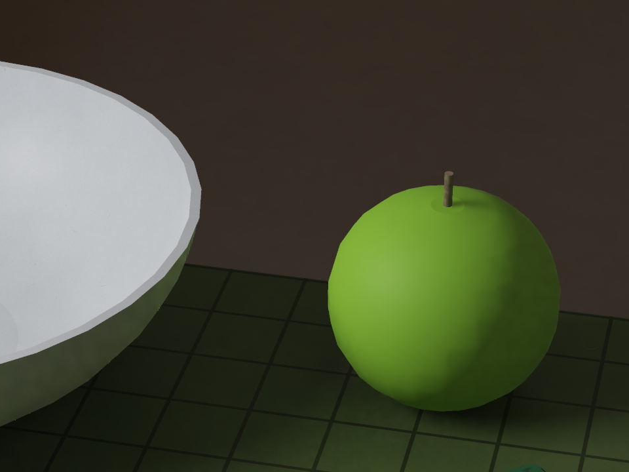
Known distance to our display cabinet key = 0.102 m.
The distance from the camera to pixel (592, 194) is 2.369 m.
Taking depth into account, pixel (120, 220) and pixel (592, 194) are 1.702 m apart.
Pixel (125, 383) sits 0.672 m from the camera.
